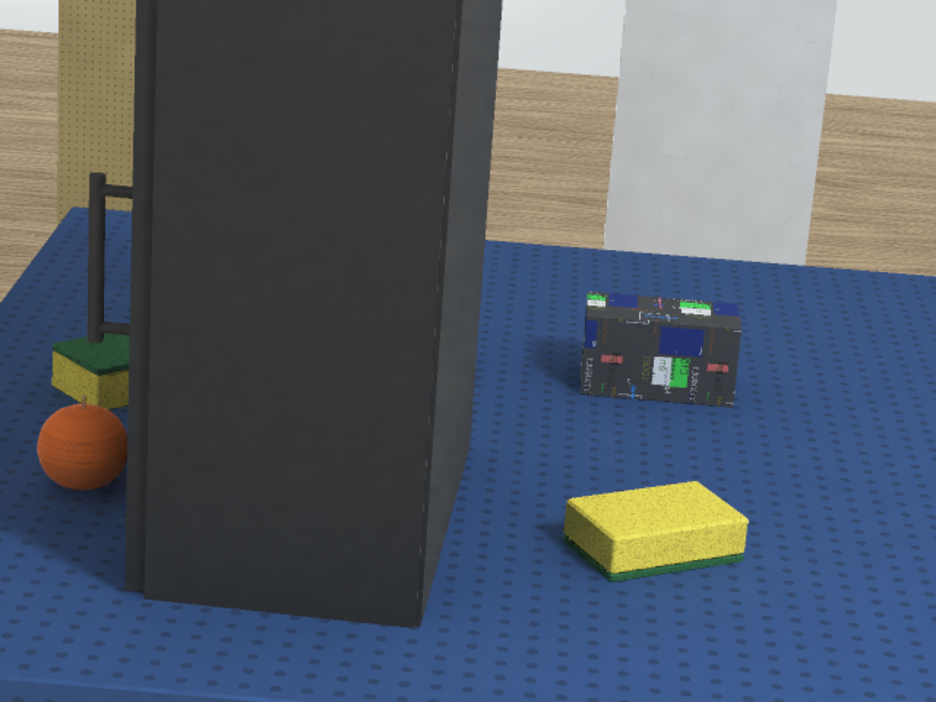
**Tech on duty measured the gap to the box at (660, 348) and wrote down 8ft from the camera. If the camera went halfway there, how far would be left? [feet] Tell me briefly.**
That comes to 4ft.

